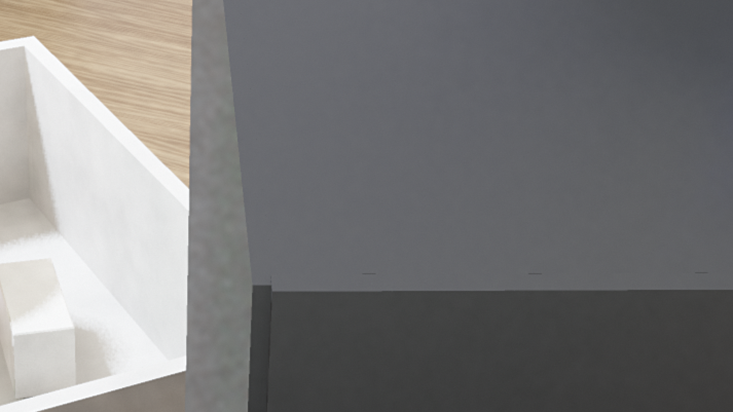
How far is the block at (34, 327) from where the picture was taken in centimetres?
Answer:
approx. 102.1 centimeters
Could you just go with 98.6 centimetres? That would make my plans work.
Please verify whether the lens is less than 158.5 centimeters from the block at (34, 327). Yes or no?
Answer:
yes
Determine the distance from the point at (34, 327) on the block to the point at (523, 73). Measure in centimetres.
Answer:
approx. 65.3 centimeters
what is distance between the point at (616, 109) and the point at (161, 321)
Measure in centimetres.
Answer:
approx. 70.3 centimeters
